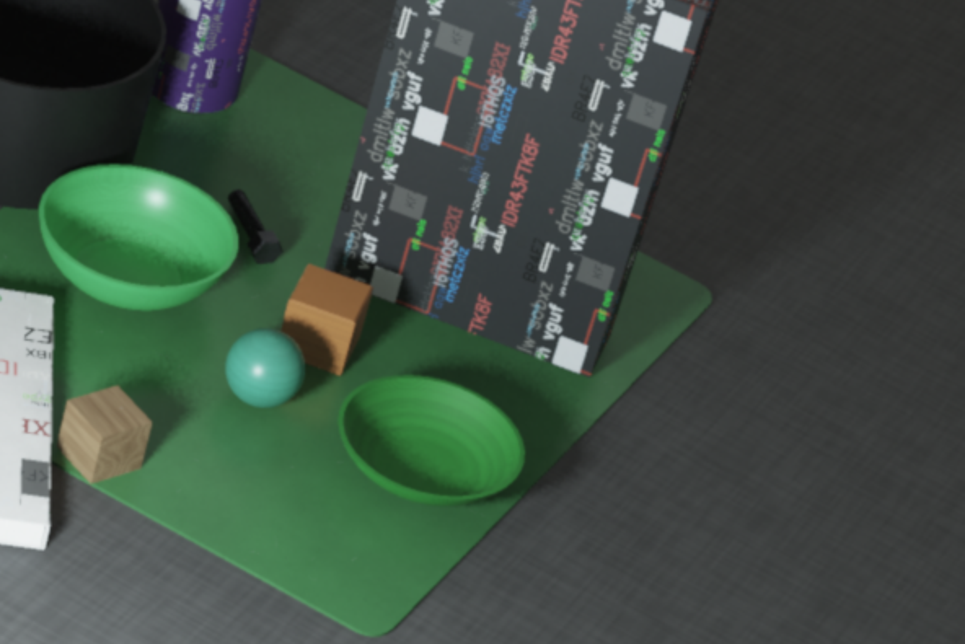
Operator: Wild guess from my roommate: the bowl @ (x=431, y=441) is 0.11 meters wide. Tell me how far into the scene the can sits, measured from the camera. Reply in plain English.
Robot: The distance between the lens and the can is 2.96 meters.
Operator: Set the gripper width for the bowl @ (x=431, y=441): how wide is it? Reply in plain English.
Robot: Edge to edge, the bowl @ (x=431, y=441) spans 0.12 meters.
